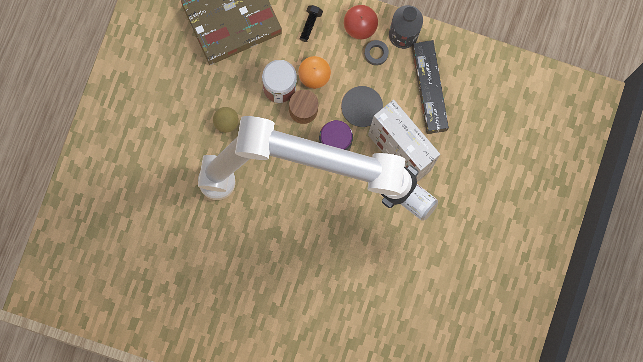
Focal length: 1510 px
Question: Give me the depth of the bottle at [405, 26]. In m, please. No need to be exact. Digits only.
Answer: 3.3

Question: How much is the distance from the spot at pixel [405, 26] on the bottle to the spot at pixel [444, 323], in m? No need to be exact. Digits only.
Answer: 0.7

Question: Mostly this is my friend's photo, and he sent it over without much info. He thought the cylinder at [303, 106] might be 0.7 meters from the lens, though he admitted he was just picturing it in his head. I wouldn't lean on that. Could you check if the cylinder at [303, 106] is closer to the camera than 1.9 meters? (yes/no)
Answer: no

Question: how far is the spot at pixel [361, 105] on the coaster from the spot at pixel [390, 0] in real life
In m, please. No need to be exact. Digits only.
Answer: 0.8

